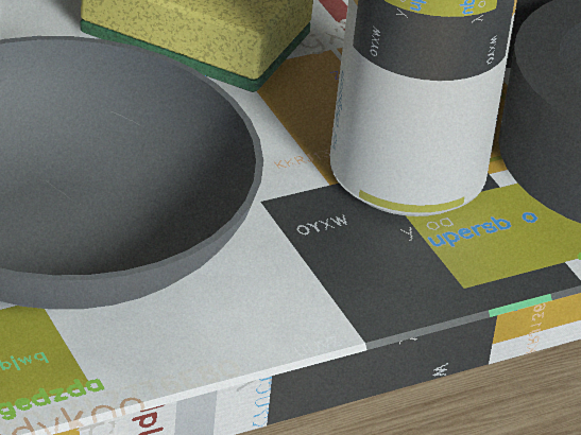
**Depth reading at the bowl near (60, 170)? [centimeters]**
100.5 centimetres.

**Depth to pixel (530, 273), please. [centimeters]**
98.6 centimetres.

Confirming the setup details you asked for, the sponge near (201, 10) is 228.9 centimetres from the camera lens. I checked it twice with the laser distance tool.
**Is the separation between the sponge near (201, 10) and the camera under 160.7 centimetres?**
No.

